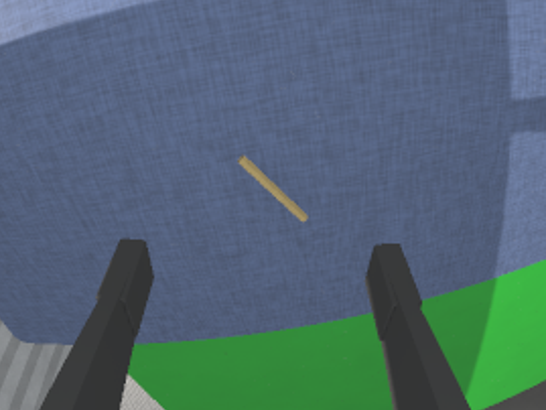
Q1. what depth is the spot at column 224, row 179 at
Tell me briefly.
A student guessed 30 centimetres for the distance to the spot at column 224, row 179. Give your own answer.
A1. 21.7 centimetres, roughly.

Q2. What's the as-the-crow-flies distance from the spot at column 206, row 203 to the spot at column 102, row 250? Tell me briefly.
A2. About 8.2 centimetres, straight-line.

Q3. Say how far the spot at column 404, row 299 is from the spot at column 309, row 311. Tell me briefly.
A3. Straight line: 18.6 centimetres.

